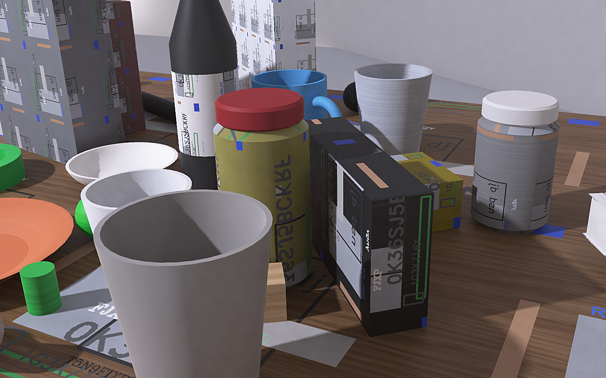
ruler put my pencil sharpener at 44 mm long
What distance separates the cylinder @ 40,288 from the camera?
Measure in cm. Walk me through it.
Actual span ≈ 3.6 cm
Edge pixels: (35, 262), (46, 315)
Span in the image = √((46 − 35)² + (315 − 262)²) = 54 px
Focal length ≈ 650 px
Depth = focal length × actual span / span in the image = 650 × 3.6 / 54 = 43.3 cm
